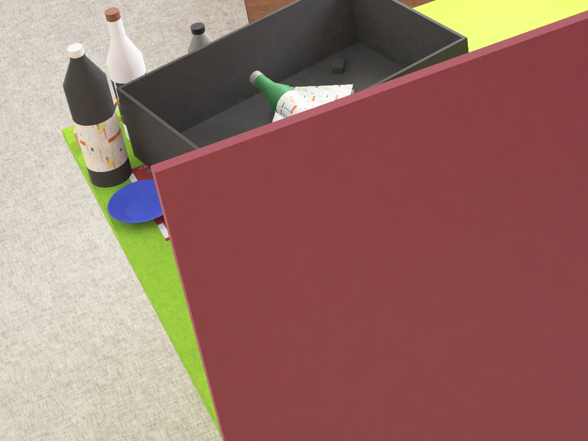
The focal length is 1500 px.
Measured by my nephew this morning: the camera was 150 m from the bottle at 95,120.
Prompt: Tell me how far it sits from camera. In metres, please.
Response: 150 m can't be right. It looks like about 2.99 m.

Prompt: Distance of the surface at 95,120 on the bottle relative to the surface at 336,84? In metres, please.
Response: ~0.57 m

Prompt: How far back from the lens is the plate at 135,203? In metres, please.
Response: Around 3.02 m.

